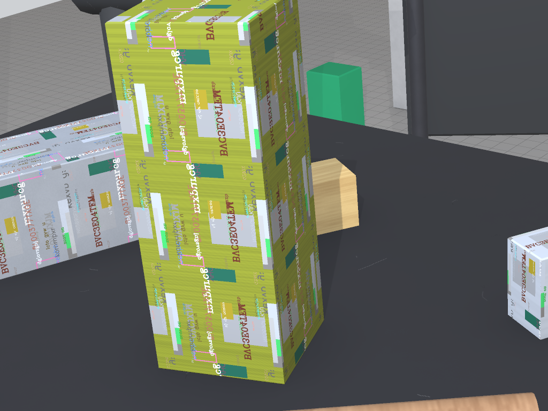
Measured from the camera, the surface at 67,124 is 778 mm away.
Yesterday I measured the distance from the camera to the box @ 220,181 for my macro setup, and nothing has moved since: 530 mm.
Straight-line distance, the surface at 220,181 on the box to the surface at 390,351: 141 mm.
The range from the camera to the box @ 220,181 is 530 mm.
